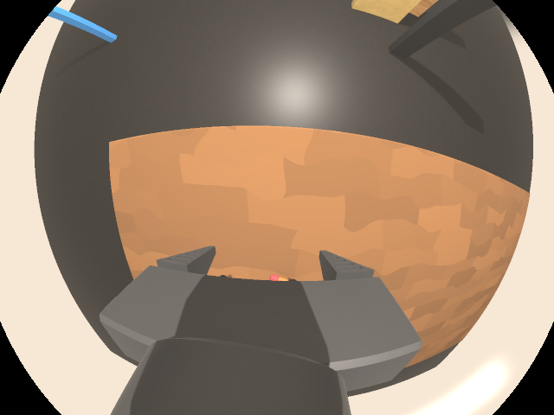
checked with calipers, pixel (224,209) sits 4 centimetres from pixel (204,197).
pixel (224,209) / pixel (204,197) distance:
4 centimetres
